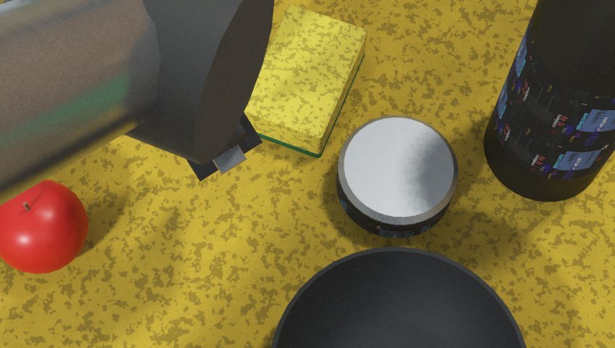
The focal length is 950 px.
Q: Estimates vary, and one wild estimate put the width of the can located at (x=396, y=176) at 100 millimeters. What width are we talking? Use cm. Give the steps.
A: Distance from the camera ~ 66.5 cm
Opposite edges: (338, 165), (454, 188)
Span in pixels = sqrt((454 - 338)**2 + (188 - 165)**2) = 118 px
Real span = distance from the camera * span in pixels / focal length = 66.5 * 118 / 950 = 8.3 cm
